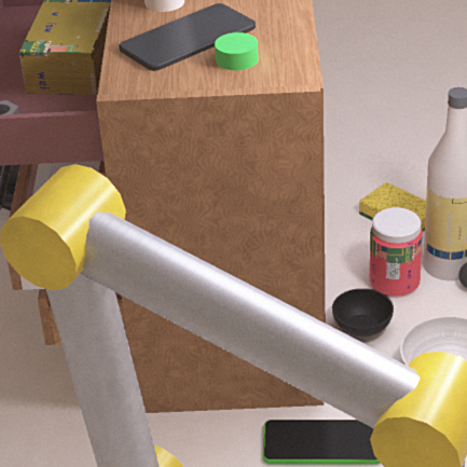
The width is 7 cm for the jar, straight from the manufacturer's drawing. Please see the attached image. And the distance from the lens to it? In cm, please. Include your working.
Real size ≈ 7.0 cm (as stated)
Opposite edges: (369, 251), (420, 252)
Size in the image = √((420 - 369)² + (252 - 251)²) = 51 px
Focal length ≈ 1300 px
Depth = focal length · real size / size in the image = 1300 · 7.0 / 51 = 178.4 cm
